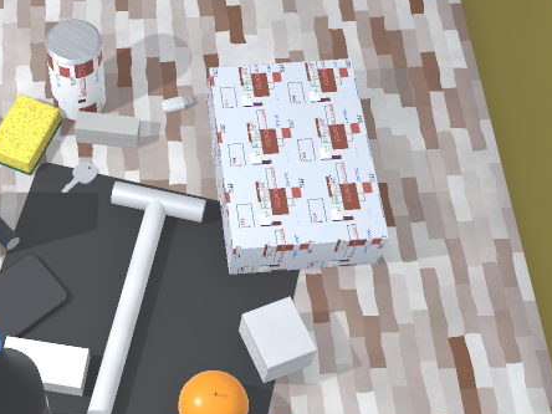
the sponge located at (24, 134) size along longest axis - 9.3 centimeters.
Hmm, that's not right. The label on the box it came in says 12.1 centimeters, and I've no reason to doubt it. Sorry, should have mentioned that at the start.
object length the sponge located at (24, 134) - 12.1 centimeters.
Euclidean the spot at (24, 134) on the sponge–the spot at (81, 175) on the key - 11.1 centimeters.
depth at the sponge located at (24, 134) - 155 centimeters.
